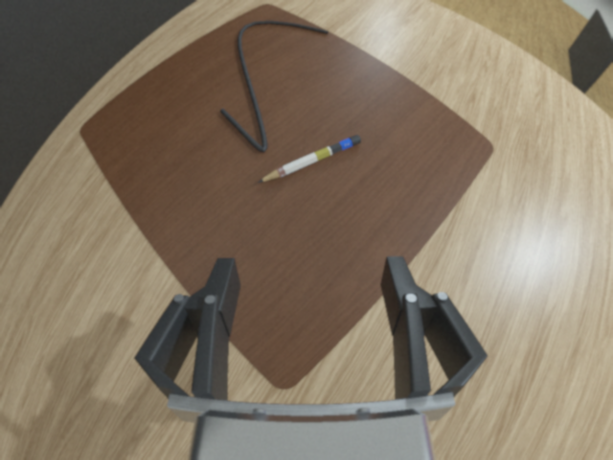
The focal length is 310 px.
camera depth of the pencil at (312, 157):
0.283 m.
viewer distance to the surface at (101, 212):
0.275 m.
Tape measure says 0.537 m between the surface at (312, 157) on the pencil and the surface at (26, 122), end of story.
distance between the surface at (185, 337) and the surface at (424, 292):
0.112 m.
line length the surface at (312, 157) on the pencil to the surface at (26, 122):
0.537 m.
